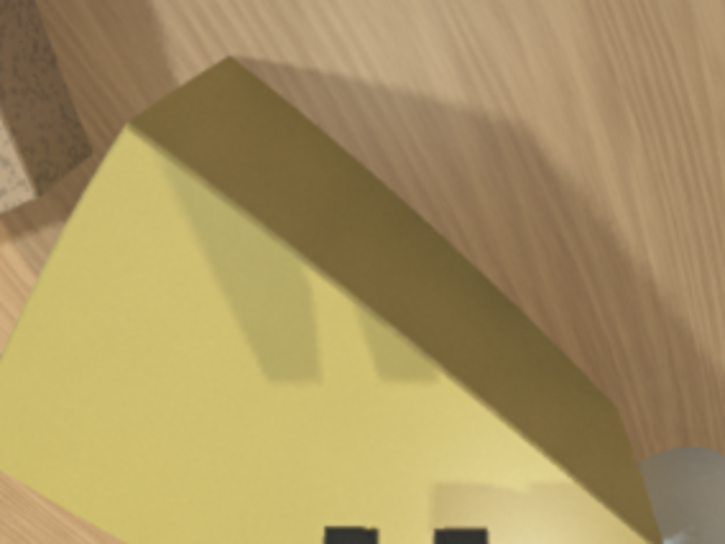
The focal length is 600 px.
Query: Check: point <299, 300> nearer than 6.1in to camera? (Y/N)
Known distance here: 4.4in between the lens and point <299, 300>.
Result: Y
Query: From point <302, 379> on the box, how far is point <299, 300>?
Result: Straight line: 0.7in.
